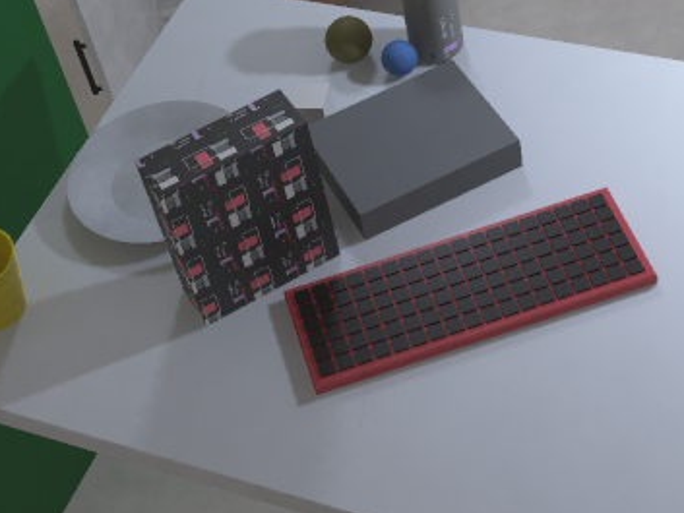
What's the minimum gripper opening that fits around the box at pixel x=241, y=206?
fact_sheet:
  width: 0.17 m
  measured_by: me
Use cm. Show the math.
Physical span ~ 17.0 cm (as stated)
Answer: 17.0 cm
